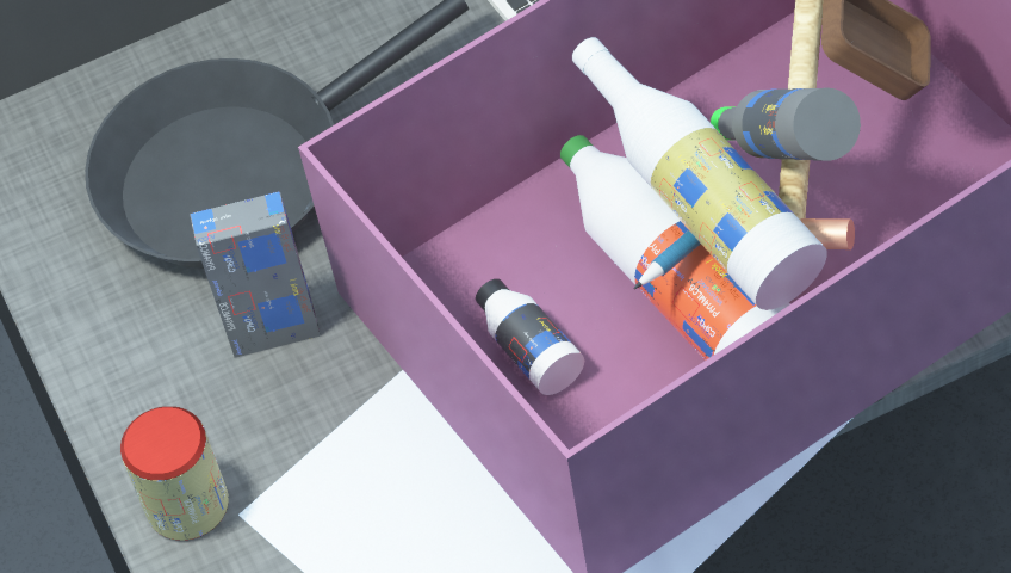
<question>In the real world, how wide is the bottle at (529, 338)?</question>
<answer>About 0.05 meters</answer>
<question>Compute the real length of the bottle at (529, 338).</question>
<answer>About 0.12 meters</answer>
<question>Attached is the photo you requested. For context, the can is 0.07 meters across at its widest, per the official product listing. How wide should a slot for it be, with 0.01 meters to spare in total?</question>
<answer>0.08 meters</answer>
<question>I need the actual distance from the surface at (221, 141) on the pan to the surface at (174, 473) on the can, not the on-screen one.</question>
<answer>About 0.43 meters</answer>
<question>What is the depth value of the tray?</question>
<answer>About 2.43 meters</answer>
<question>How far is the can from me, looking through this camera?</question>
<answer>About 2.3 meters</answer>
